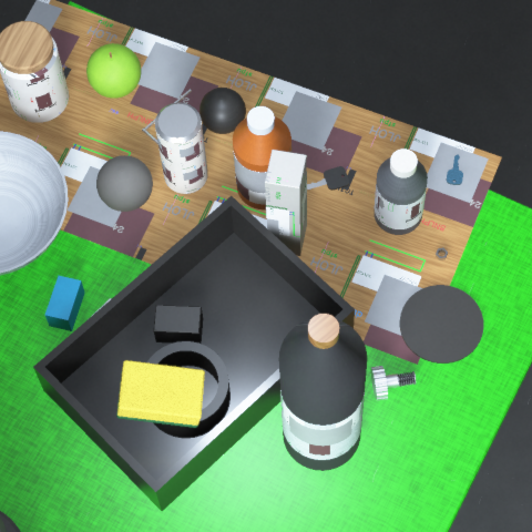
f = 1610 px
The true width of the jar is 0.2 ft.
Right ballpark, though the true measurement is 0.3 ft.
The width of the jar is 0.3 ft.
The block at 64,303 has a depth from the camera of 7.8 ft.
